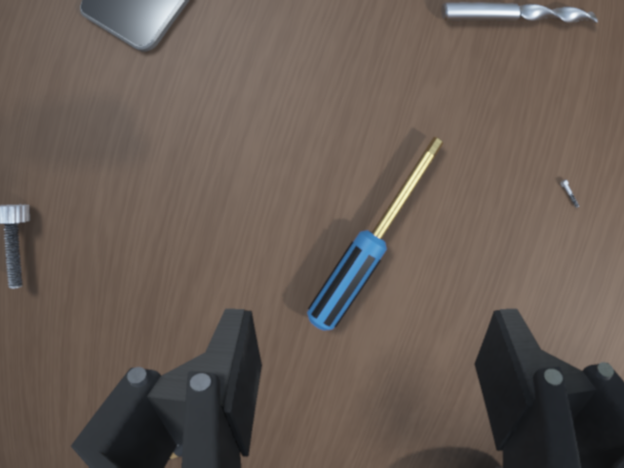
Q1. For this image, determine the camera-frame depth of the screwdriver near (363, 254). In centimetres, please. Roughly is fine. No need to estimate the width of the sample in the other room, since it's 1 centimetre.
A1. Along the camera's viewing axis, the screwdriver near (363, 254) is 22 centimetres out.

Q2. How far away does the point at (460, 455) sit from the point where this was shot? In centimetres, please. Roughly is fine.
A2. Along the camera's viewing axis, the point at (460, 455) is 25 centimetres out.

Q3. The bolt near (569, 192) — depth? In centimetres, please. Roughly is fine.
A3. Relative to the camera, the bolt near (569, 192) sits at a depth of 22 centimetres.

